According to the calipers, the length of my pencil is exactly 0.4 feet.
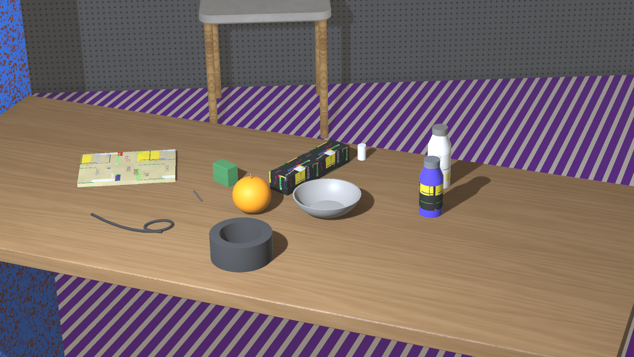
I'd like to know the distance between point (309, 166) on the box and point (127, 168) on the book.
Around 1.2 feet
